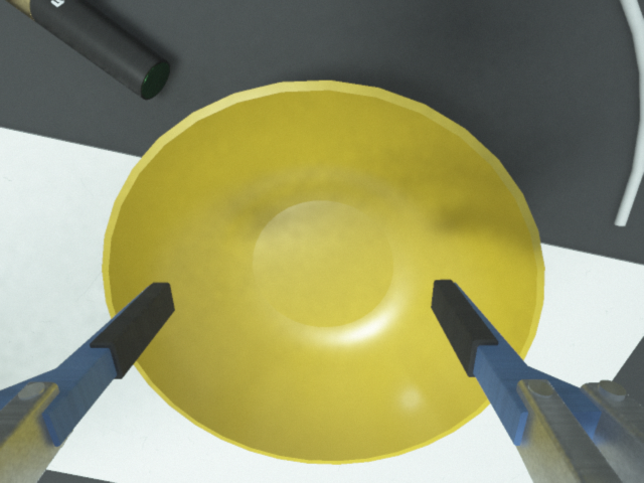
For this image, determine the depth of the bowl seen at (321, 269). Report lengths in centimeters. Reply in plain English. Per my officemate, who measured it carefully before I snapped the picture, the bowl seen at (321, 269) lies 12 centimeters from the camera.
The distance between the lens and the bowl seen at (321, 269) is 12 centimeters.
